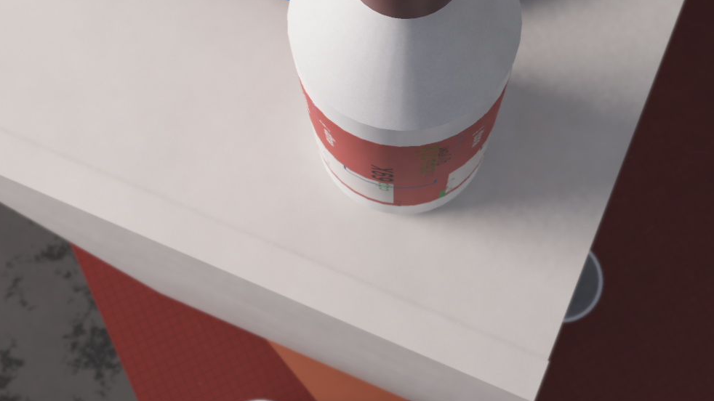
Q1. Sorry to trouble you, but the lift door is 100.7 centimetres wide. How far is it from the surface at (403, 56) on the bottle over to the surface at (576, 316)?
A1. 65.6 centimetres

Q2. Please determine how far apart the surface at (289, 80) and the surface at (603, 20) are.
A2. 12.6 centimetres

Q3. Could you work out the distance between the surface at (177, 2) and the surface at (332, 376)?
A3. 59.7 centimetres

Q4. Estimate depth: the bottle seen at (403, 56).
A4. 24.7 centimetres

